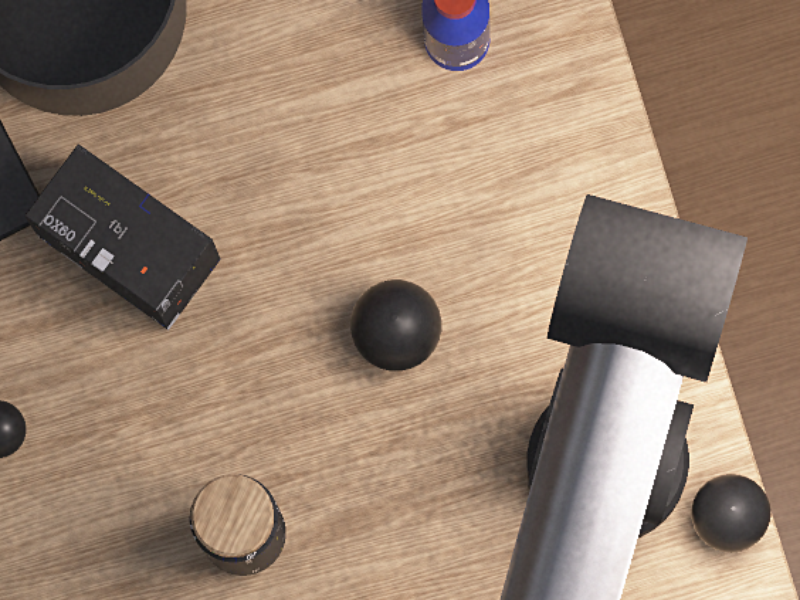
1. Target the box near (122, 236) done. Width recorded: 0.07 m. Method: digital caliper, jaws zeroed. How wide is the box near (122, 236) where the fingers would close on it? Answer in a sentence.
The physical width of the box near (122, 236) comes out to 0.07 m.
